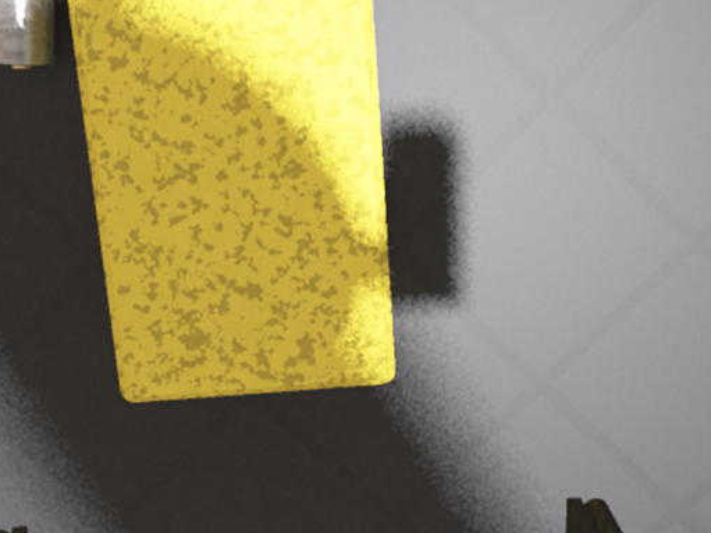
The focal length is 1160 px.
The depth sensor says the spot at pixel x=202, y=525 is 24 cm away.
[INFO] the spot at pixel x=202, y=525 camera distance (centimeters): 24
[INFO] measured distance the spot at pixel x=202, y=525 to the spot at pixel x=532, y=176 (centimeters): 10
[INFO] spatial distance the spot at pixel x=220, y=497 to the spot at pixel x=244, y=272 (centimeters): 6
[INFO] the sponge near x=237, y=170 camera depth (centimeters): 19
